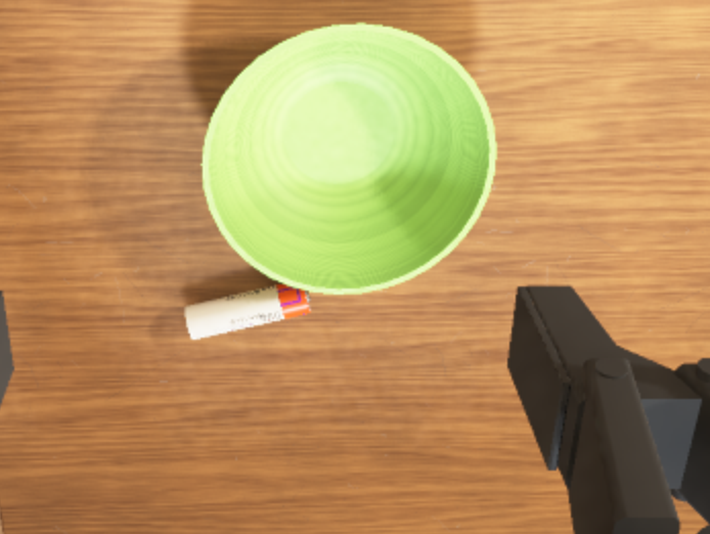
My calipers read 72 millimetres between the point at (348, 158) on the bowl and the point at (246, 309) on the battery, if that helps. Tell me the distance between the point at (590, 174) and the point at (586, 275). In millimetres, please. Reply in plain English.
It comes to 45 millimetres.
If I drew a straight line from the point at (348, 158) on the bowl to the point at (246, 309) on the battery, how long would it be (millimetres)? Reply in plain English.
That's given as 72 millimetres.
